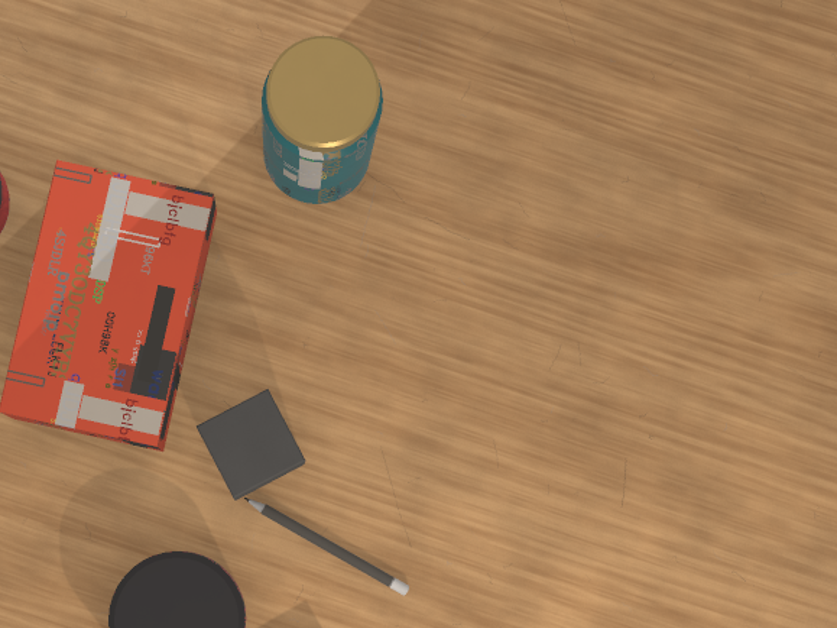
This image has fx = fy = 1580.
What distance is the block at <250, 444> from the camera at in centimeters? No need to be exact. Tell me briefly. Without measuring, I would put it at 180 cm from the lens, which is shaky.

Approximately 97 cm.

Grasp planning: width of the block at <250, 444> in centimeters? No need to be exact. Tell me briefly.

5 cm, roughly.

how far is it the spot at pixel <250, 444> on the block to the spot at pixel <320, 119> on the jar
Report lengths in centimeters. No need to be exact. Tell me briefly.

Around 20 cm.

